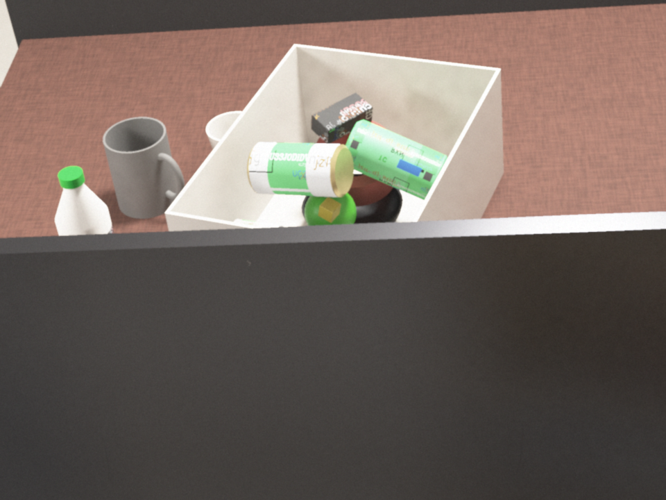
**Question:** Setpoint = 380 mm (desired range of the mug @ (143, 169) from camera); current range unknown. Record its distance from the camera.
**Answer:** approximately 1908 mm

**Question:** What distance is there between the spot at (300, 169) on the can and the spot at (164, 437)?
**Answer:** approximately 601 mm

